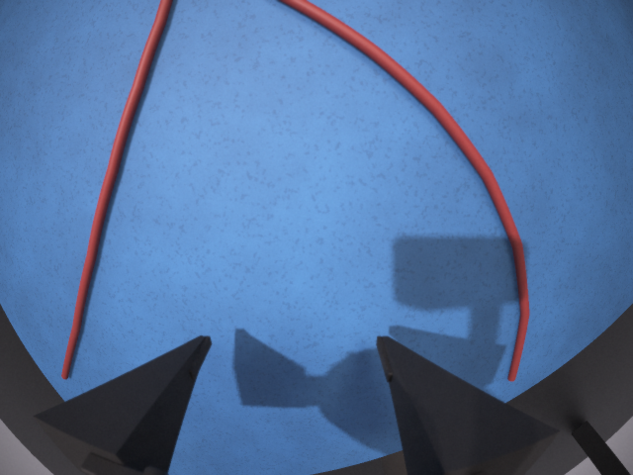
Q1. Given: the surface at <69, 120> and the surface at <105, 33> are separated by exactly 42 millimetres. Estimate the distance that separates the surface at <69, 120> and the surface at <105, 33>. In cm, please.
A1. 4.2

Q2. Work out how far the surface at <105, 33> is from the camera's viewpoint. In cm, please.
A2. 7.9

